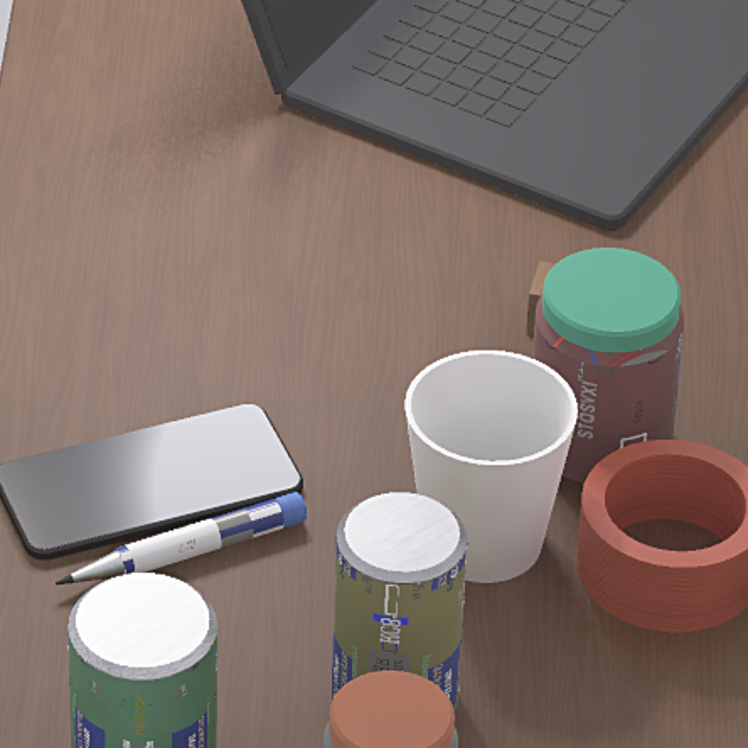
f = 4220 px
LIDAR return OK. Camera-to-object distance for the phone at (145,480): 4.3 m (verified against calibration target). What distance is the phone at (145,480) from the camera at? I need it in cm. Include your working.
Distance from the camera ≈ 430.0 cm (given)
No estimate is needed, so the answer is 430.0 cm.
